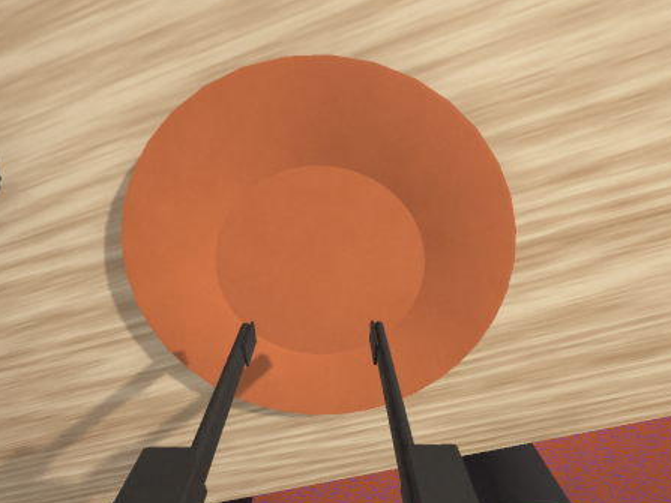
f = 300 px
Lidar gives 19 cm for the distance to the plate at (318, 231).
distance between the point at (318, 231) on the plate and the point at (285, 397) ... 13.9 cm
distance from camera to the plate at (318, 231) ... 19 cm
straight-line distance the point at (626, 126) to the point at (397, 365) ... 20.5 cm
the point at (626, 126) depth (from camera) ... 17.4 cm
